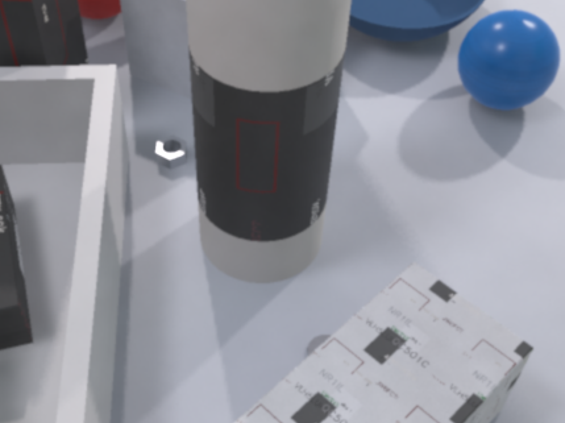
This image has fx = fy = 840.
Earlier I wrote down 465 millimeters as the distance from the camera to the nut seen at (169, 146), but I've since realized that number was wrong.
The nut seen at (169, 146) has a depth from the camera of 566 millimeters.
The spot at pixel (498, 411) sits 449 millimeters from the camera.
